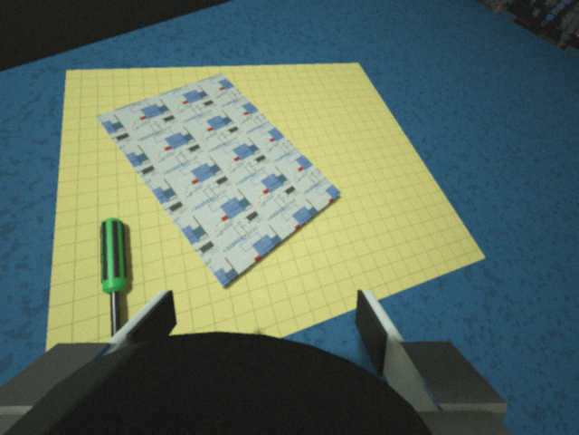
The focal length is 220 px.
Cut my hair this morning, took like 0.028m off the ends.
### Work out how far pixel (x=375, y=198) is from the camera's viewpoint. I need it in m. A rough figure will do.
Approx. 0.28m

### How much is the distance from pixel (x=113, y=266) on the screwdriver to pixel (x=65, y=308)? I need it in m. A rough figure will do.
Approx. 0.05m

